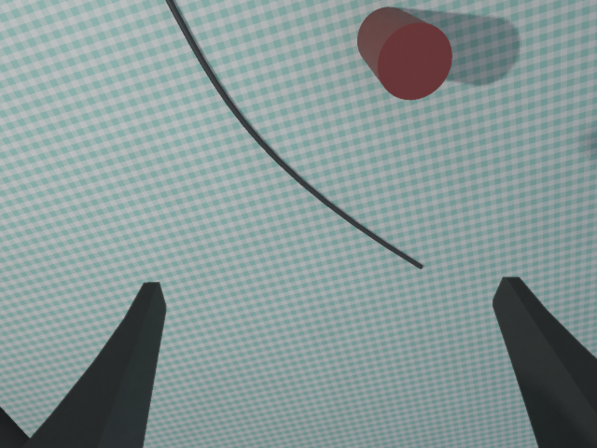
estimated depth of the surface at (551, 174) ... 39.2 cm
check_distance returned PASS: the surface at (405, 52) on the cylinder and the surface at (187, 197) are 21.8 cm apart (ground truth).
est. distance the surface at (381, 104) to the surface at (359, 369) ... 29.1 cm
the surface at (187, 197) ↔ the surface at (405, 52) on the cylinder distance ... 21.8 cm
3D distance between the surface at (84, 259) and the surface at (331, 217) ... 22.8 cm
